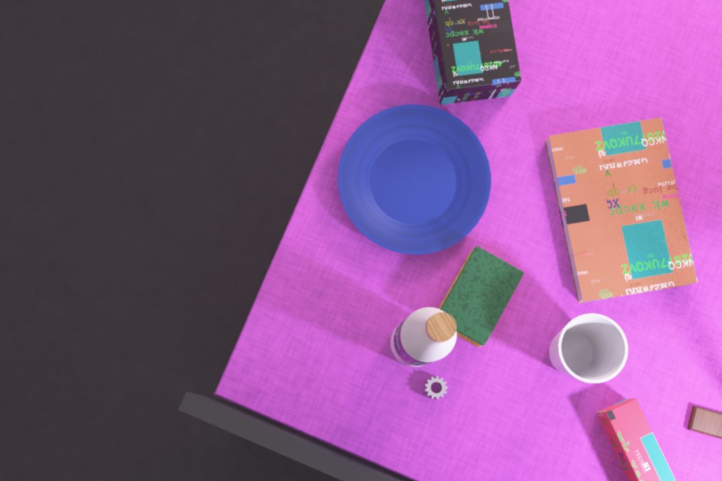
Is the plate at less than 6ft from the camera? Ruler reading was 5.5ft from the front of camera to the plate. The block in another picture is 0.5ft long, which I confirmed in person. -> yes
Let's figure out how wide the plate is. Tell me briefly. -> The span of the plate from edge to edge is 0.8ft.
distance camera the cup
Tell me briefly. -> The depth of the cup is 5.4ft.
